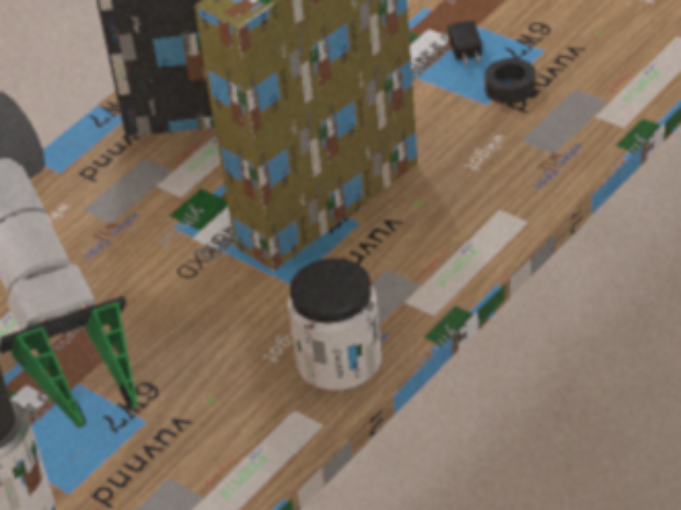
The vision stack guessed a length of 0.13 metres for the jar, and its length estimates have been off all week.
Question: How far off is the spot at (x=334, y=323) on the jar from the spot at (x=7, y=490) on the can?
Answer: 0.37 metres

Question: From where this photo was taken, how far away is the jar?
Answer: 1.61 metres

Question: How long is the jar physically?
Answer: 0.11 metres

